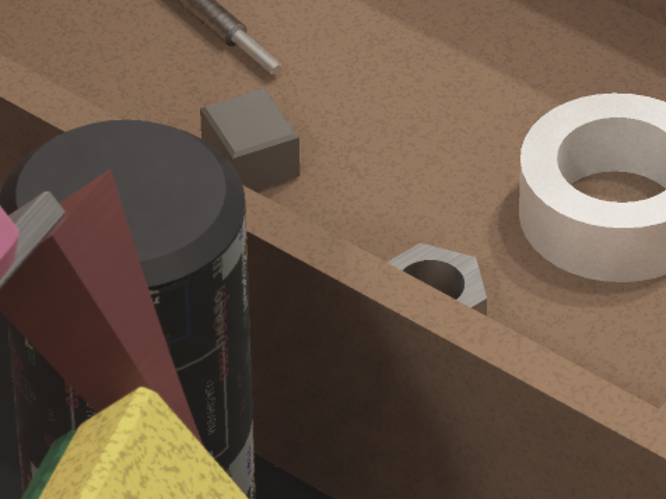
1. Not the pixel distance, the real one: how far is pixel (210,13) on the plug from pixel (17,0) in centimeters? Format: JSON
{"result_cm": 5.5}
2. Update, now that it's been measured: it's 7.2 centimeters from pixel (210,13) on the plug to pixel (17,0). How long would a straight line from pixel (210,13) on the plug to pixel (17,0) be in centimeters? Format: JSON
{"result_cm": 7.2}
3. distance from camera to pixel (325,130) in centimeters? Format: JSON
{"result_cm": 146.6}
